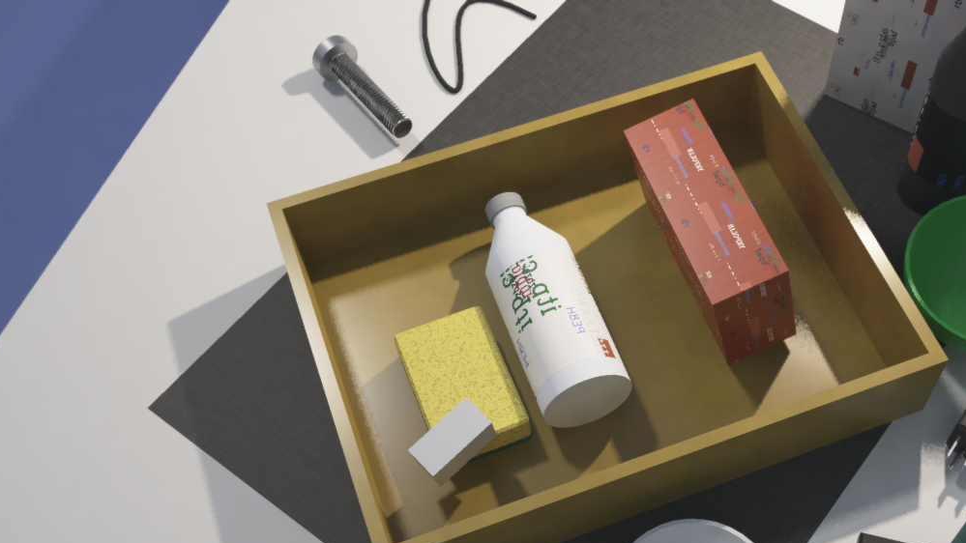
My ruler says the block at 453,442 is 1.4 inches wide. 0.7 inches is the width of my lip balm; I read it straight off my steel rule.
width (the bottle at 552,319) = 2.8 inches.
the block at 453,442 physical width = 1.4 inches.
